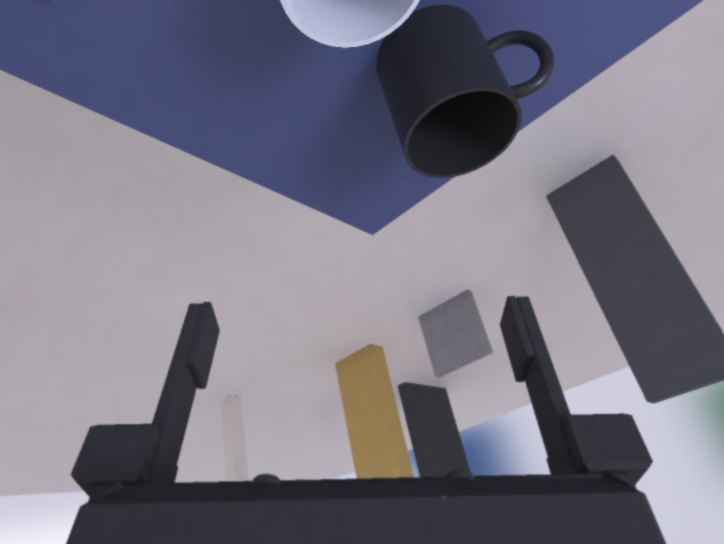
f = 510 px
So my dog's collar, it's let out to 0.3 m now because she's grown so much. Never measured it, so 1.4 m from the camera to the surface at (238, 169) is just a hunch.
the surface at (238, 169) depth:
0.474 m.
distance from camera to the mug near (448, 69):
0.338 m.
